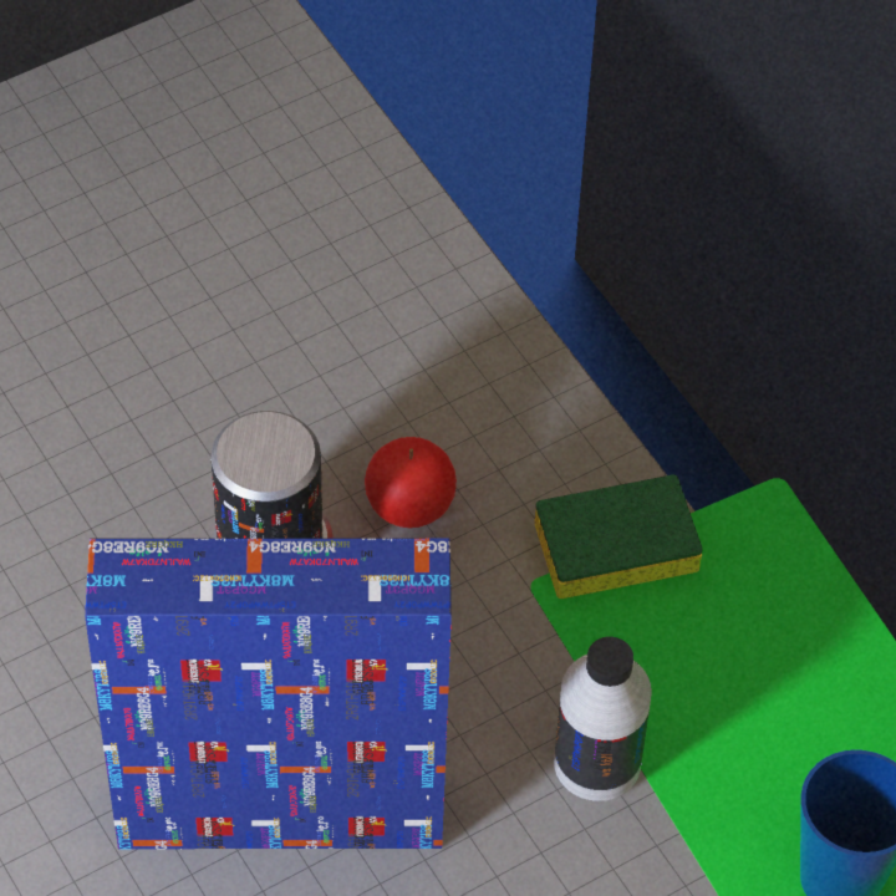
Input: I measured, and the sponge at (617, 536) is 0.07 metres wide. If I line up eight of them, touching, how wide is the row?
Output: 0.56 metres.
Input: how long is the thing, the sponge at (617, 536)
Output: 0.1 metres.
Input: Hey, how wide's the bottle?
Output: 0.05 metres.
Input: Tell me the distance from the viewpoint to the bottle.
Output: 1.91 metres.
